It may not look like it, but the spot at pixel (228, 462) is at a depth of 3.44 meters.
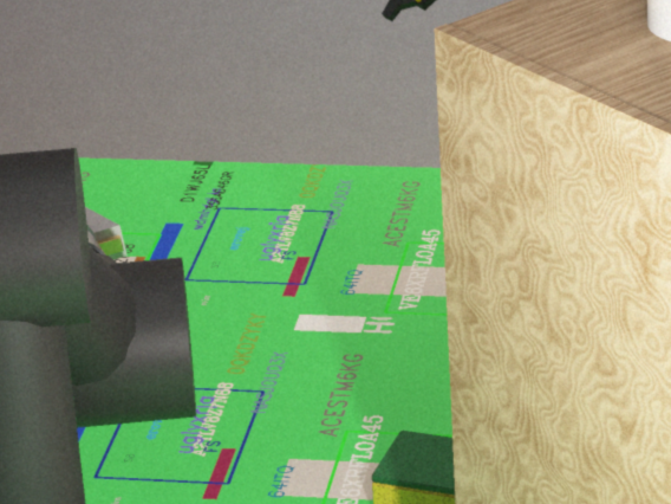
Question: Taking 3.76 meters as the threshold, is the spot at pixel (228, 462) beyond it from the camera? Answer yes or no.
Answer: no

